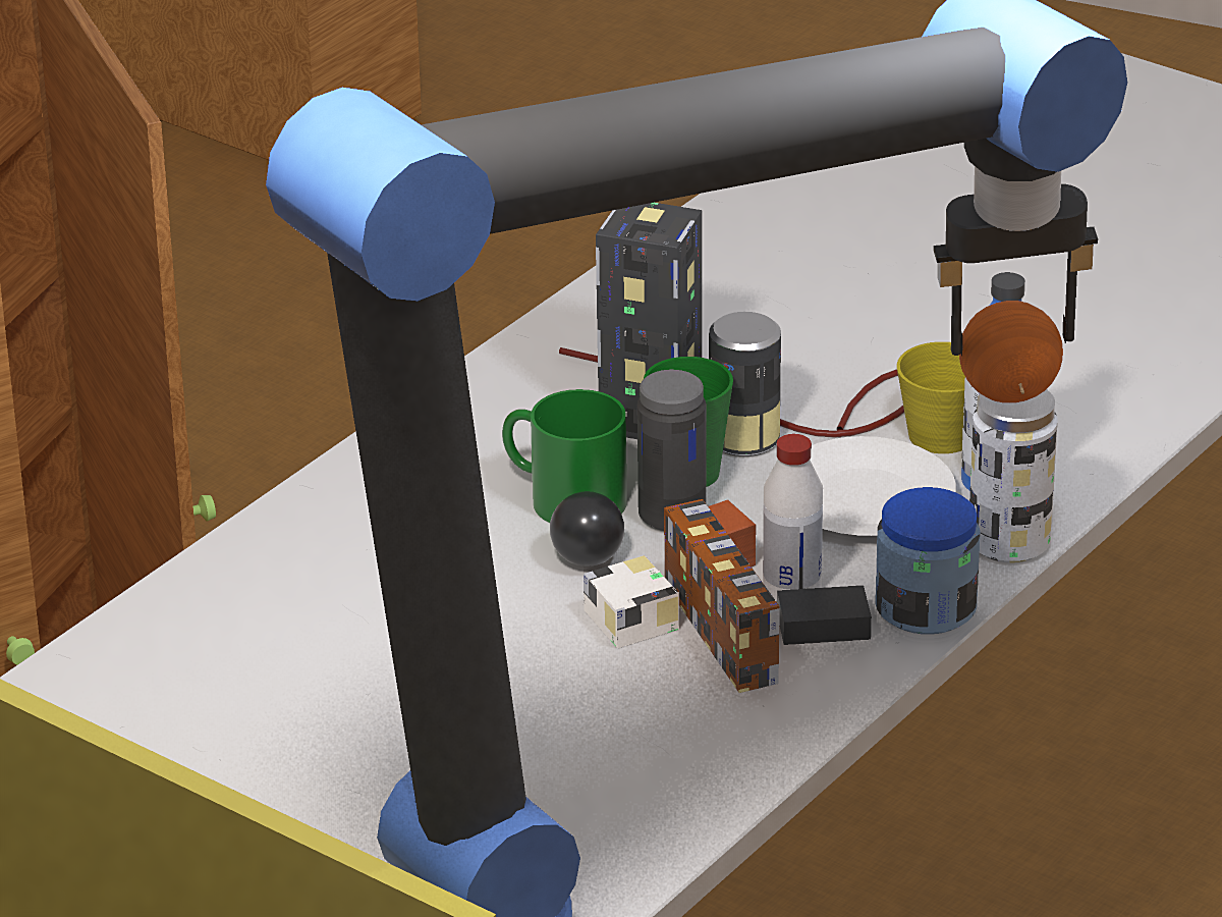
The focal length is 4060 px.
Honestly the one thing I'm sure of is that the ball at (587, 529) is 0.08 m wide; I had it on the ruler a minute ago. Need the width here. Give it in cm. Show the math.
True span = 8.0 cm (from the question)
Answer: 8.0 cm
